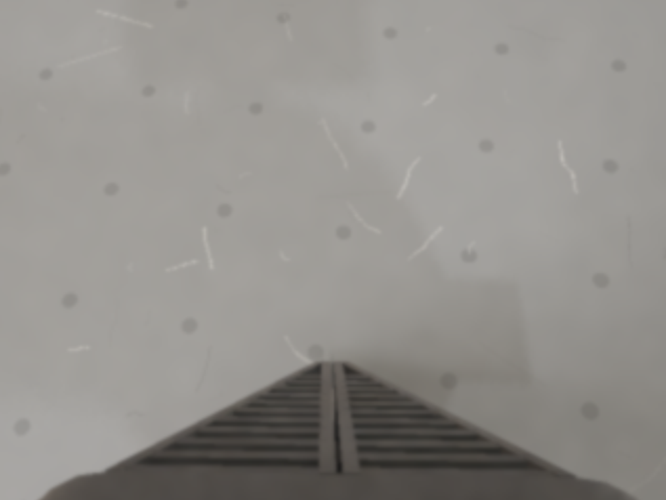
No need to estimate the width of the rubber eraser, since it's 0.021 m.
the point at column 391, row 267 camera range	0.173 m
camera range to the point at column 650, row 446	0.157 m
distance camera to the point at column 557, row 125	0.185 m
